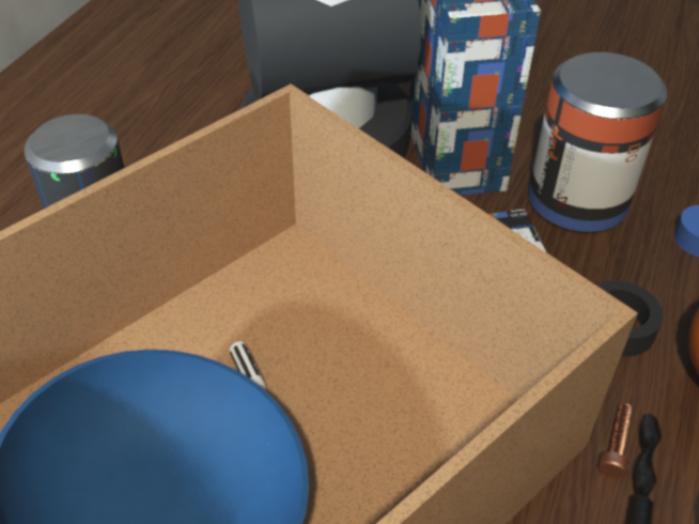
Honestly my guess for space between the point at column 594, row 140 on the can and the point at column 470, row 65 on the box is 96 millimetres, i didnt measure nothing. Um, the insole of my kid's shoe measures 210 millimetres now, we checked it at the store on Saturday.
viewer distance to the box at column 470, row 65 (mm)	562
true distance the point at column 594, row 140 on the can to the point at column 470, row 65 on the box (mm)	95
